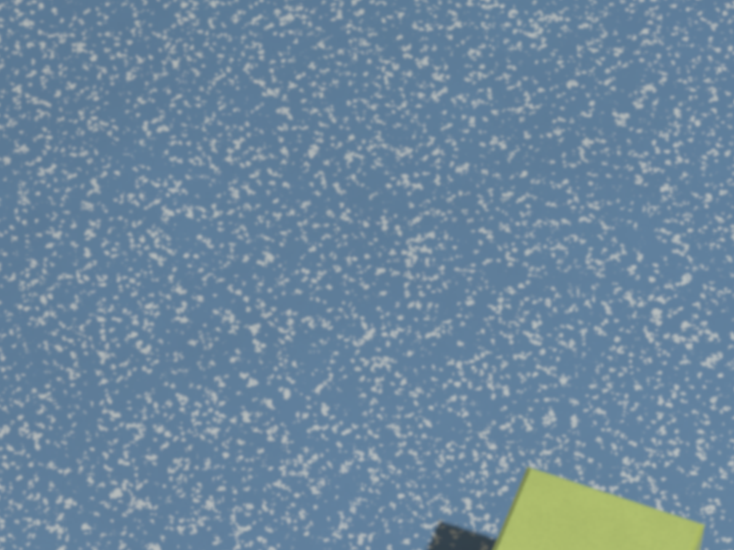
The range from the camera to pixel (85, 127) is 1 m.
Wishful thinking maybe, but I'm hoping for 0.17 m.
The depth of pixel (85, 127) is 1 m.
